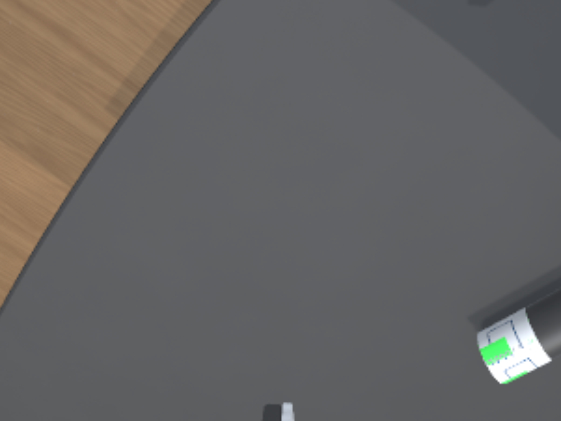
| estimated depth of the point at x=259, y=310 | 12.2 inches. |
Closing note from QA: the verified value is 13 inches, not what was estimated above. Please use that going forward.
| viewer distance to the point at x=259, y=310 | 13 inches. |
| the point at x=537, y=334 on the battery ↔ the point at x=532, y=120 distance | 4.8 inches. |
